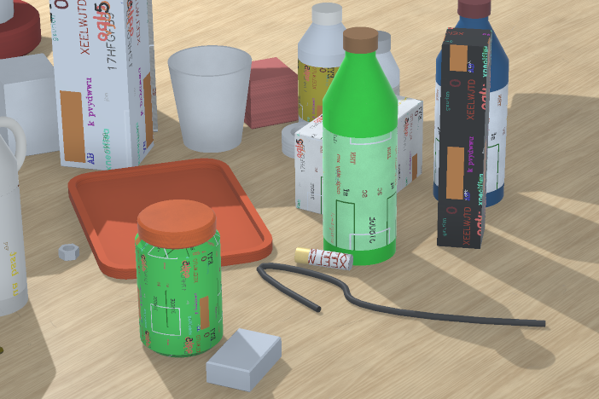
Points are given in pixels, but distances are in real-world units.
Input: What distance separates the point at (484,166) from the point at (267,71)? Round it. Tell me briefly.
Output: approx 0.3 metres
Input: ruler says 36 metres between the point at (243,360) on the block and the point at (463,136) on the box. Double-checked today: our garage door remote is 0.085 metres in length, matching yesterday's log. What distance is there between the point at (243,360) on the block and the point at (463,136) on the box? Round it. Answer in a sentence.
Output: It looks closer to 0.3 metres, so I'd double-check that 36 metres.
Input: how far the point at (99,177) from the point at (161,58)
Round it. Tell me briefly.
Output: Looks like 0.3 metres.
